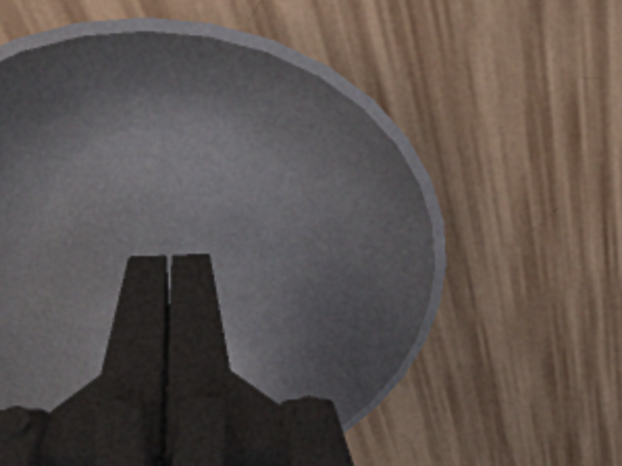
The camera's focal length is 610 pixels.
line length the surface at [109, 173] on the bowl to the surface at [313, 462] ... 5 inches
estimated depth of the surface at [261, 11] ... 6.7 inches
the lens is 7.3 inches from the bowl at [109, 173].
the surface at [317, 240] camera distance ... 8.2 inches
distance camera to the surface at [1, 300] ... 7.6 inches
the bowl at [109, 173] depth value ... 7.3 inches
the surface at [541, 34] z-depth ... 7.7 inches
